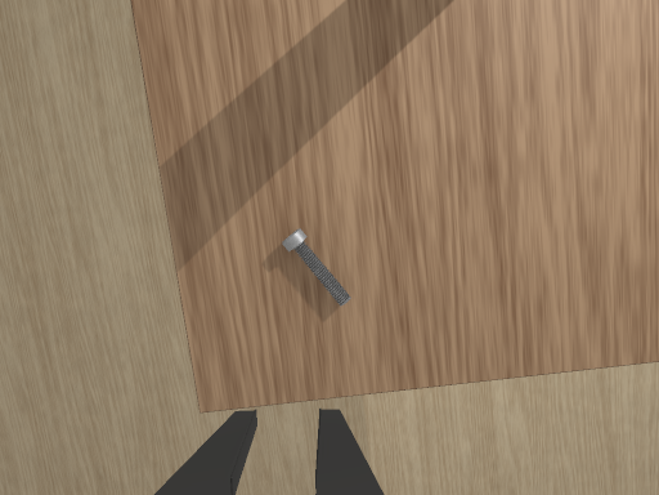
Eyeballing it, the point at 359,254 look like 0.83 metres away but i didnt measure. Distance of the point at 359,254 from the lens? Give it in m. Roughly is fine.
0.43 metres
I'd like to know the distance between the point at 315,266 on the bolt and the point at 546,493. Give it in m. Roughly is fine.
1.61 metres
